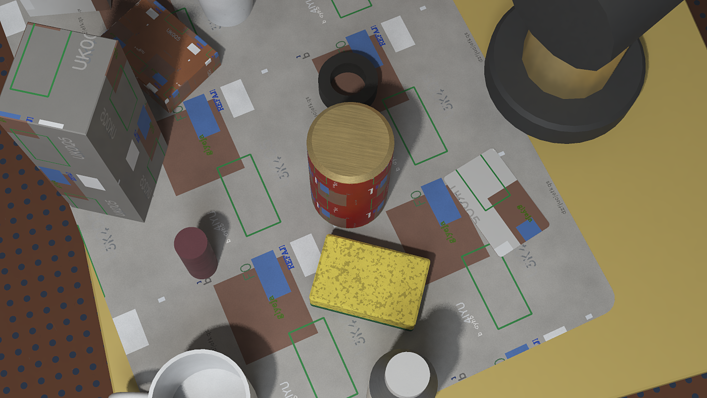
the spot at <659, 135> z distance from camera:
0.84 m
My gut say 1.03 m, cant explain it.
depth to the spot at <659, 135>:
0.84 m
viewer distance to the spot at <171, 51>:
0.831 m
